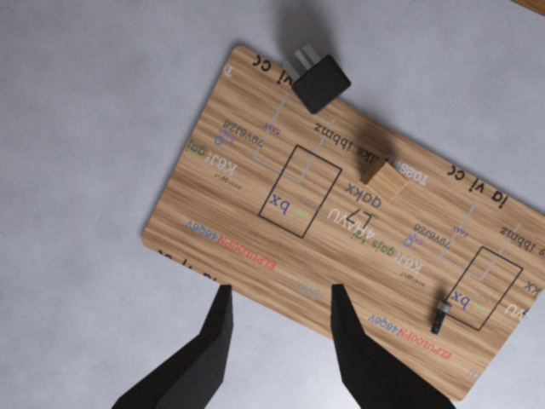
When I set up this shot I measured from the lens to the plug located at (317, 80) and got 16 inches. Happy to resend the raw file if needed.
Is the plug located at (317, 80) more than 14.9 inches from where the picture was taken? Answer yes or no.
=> Yes
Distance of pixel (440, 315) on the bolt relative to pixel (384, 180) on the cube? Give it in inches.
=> 7.3 inches
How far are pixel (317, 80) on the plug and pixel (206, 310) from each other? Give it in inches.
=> 11.7 inches
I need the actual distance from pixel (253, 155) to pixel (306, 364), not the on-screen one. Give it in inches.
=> 10.6 inches
